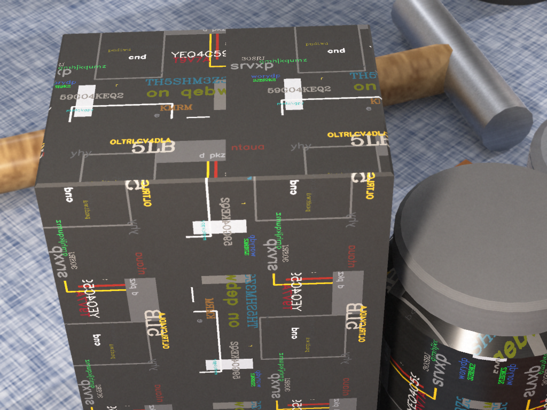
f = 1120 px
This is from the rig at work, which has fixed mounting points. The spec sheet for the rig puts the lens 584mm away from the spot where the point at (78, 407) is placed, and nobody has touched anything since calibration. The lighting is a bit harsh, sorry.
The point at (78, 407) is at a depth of 584mm.
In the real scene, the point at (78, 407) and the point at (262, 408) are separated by 139mm, point to point.
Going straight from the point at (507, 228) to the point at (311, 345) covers 97mm.
